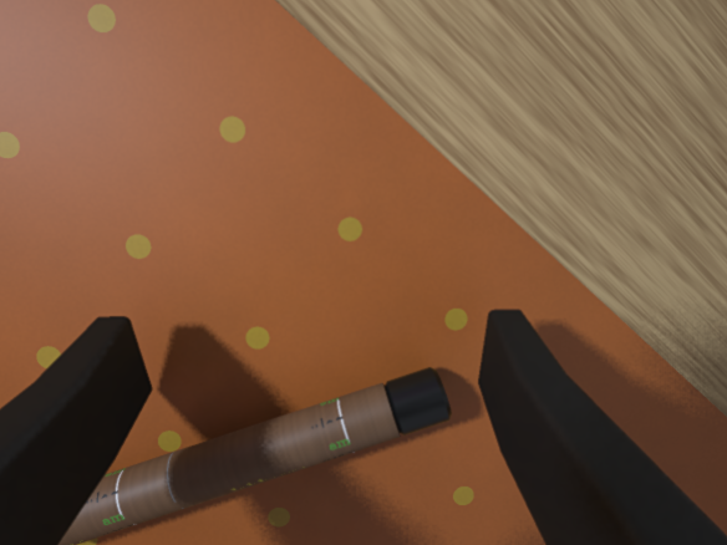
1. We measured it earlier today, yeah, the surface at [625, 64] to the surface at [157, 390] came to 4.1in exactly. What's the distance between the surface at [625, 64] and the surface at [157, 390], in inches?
4.1
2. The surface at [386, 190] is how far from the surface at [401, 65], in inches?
0.9
